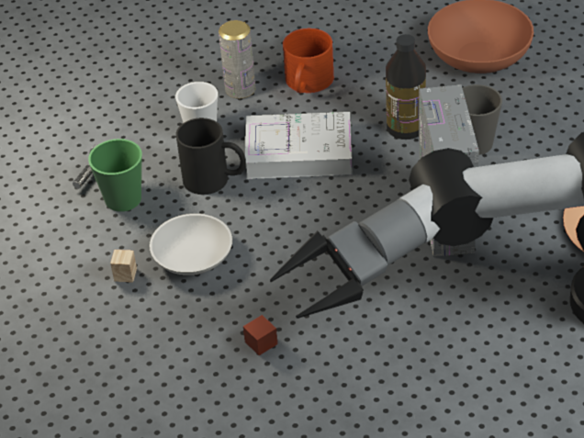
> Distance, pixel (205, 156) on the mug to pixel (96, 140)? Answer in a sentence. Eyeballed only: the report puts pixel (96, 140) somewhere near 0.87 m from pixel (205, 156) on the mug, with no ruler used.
In the real scene, pixel (205, 156) on the mug and pixel (96, 140) are separated by 0.26 m, point to point.
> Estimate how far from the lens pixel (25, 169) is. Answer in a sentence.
The range from the camera to pixel (25, 169) is 2.47 m.
